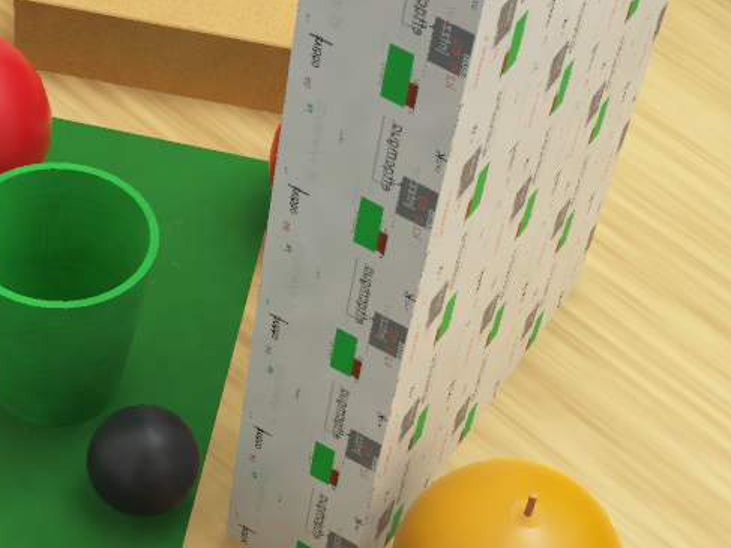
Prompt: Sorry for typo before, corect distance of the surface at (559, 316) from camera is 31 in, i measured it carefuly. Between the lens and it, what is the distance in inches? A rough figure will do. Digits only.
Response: 31

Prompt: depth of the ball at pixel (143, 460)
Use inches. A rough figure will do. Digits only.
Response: 26

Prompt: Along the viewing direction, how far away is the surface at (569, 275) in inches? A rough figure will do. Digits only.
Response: 31

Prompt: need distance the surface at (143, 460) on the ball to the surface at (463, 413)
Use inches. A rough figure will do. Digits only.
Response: 5

